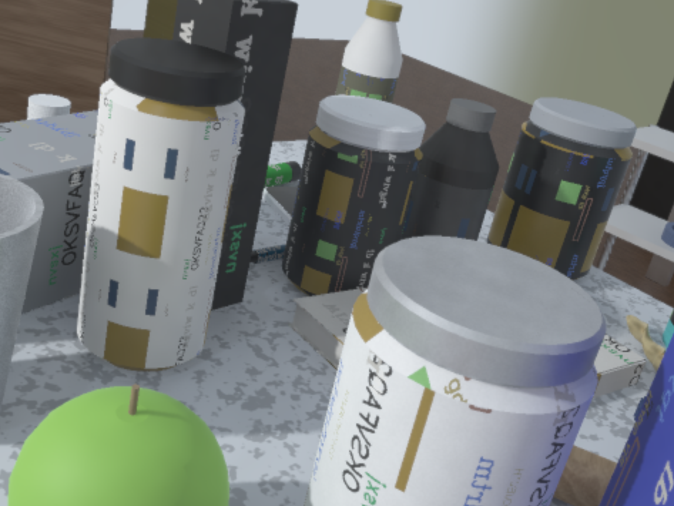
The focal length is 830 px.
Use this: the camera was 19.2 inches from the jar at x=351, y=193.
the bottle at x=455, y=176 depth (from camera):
21.8 inches
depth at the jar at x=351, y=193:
19.2 inches
